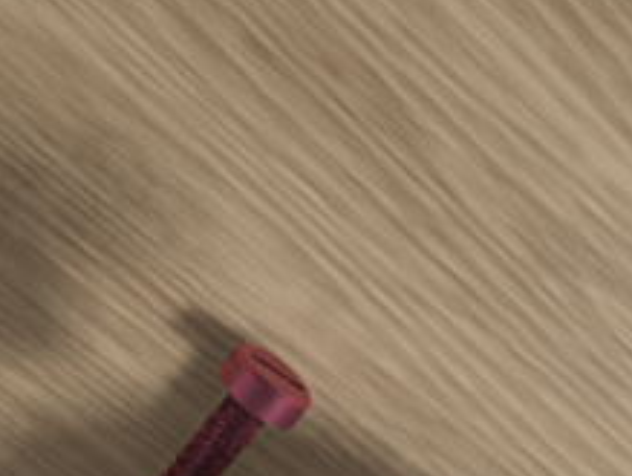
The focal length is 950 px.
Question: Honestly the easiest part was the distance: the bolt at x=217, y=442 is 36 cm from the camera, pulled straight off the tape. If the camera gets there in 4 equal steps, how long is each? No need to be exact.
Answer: Going by the figure you gave, it's 9 cm.

